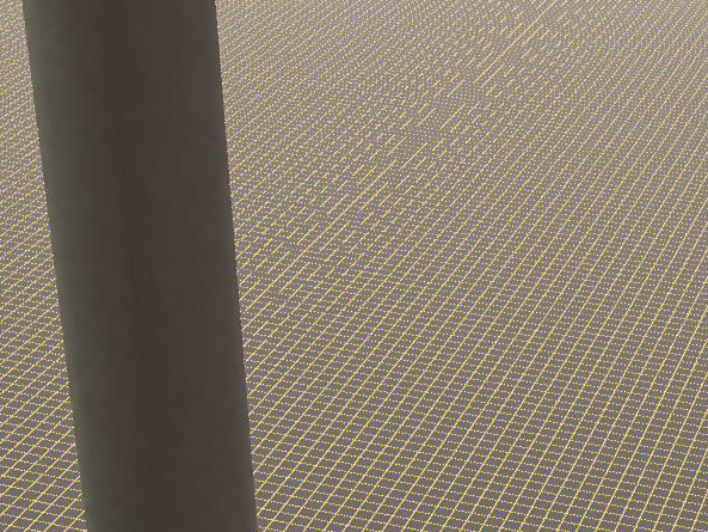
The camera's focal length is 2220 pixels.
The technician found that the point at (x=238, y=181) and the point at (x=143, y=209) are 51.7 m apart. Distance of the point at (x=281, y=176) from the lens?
79.7 inches.
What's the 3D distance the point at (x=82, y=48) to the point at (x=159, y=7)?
1 inch.
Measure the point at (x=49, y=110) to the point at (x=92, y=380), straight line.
3.8 inches.
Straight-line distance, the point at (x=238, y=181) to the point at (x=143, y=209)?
Roughly 51.7 inches. The 51.7 m figure must have the wrong number or unit.
